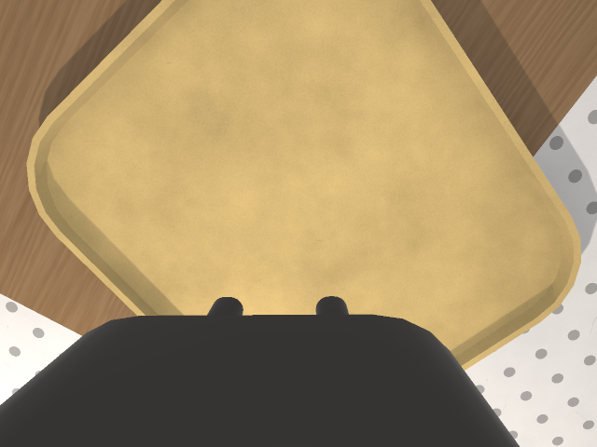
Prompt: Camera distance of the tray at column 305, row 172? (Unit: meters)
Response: 0.205 metres

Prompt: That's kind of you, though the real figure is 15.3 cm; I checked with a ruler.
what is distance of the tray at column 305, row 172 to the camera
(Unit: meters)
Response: 0.153 metres

